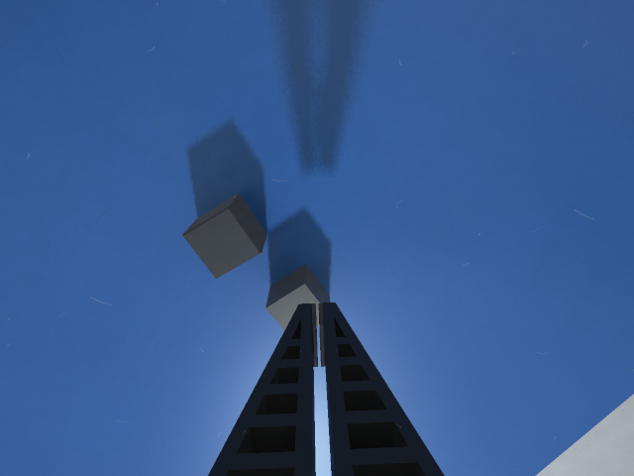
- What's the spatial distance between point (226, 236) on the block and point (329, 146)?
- 5.8 cm
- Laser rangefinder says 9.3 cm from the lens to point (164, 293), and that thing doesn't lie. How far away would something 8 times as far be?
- 74.4 cm
